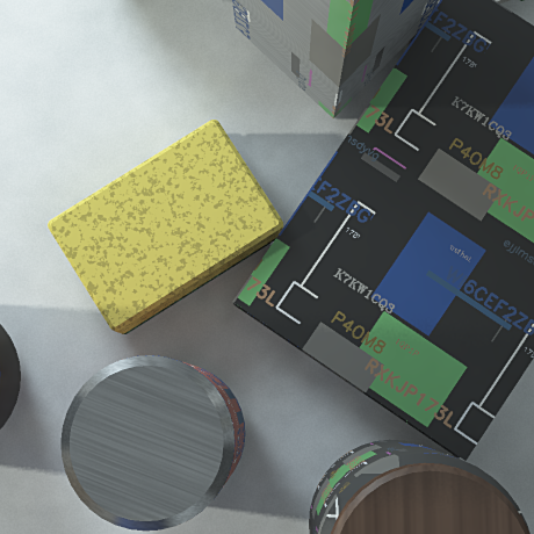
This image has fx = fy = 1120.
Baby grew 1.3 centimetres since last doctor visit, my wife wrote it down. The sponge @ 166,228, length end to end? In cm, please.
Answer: roughly 9.3 centimetres
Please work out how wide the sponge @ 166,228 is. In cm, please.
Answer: roughly 6.4 centimetres
